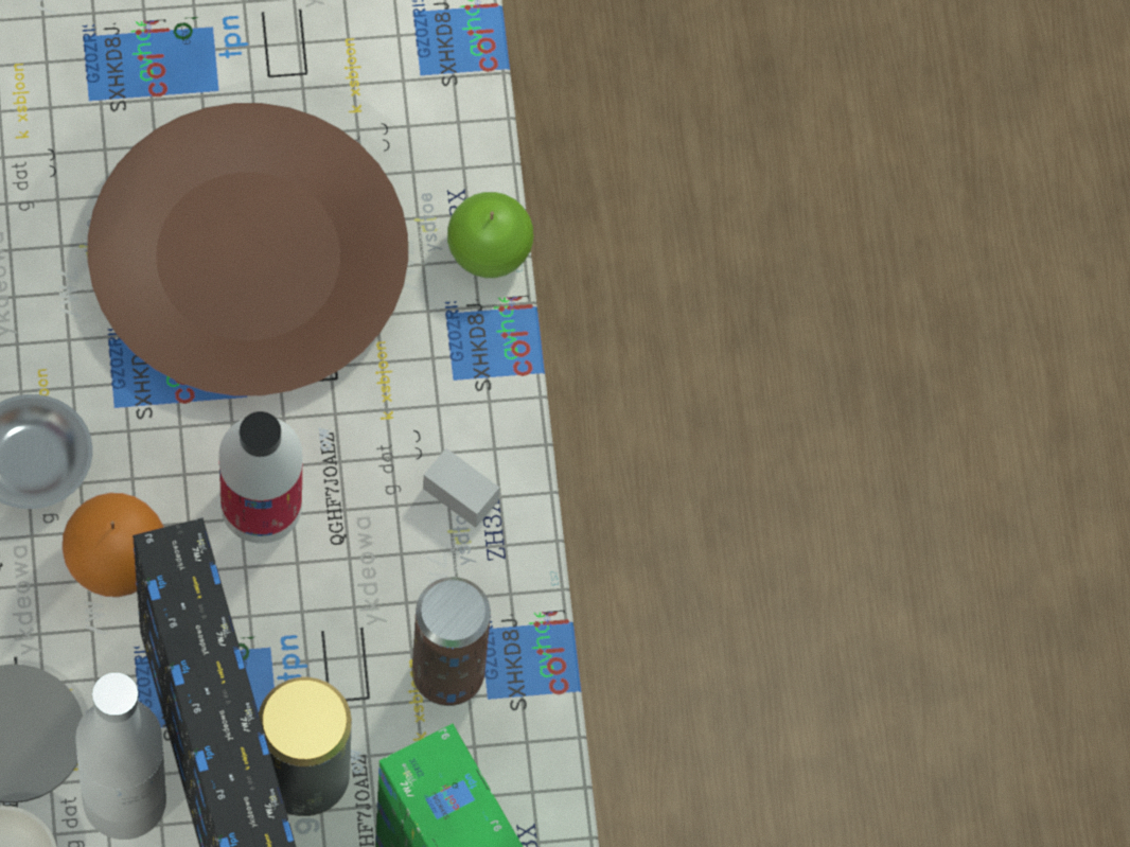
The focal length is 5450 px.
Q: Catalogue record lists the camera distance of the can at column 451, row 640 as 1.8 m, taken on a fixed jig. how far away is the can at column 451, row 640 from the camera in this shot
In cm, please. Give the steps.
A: Depth = 180.0 cm, as given
There's nothing to calculate: the depth is 180.0 cm.
